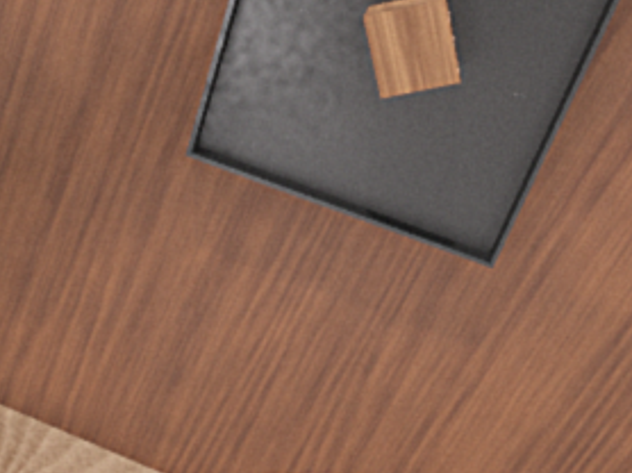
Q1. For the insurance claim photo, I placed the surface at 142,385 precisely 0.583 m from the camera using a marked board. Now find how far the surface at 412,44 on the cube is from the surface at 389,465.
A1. 0.306 m

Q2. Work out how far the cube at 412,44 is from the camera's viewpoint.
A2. 0.423 m

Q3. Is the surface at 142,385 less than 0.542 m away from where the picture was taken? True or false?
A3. False

